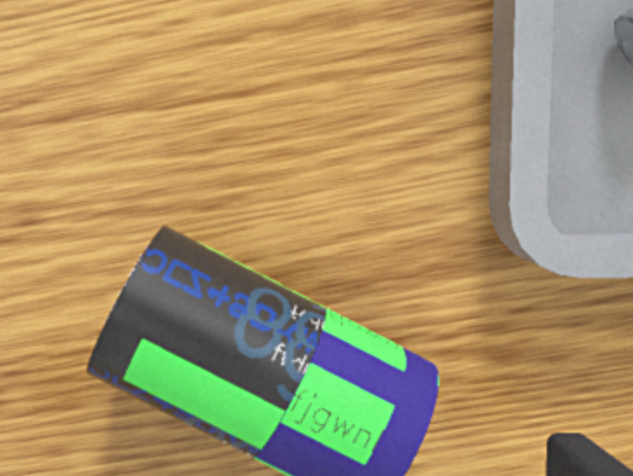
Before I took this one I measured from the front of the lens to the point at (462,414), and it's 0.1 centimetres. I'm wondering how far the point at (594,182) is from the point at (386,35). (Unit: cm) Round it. About 5 centimetres, straight-line.
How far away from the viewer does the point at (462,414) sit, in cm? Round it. That 0.1 centimetres doesn't fit this picture. I'd estimate 18 centimetres.
